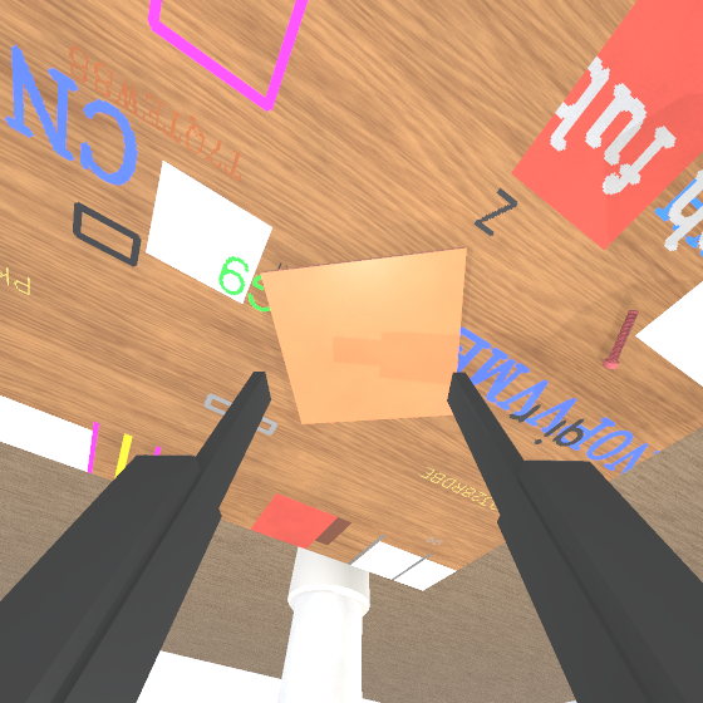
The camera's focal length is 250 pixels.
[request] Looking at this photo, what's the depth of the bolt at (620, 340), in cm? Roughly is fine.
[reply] 14
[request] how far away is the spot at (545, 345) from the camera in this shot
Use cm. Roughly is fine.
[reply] 15
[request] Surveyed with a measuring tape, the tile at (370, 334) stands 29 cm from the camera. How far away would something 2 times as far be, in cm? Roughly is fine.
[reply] 58
